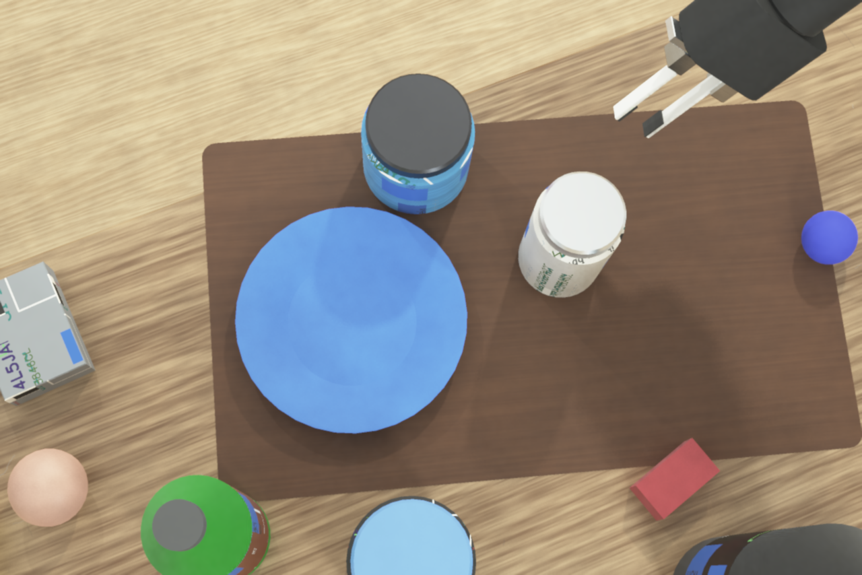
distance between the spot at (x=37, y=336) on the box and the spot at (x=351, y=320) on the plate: 23.8 cm
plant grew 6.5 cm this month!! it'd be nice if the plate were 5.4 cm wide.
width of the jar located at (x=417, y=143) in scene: 8.4 cm
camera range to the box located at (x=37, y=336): 91.4 cm
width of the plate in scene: 17.8 cm
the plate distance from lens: 95.1 cm
